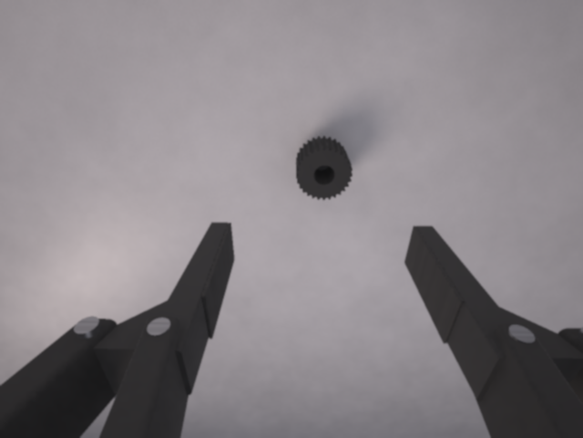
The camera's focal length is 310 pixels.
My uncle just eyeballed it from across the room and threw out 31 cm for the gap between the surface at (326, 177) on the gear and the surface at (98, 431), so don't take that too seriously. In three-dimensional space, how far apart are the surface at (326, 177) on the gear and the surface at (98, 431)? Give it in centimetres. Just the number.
42.8

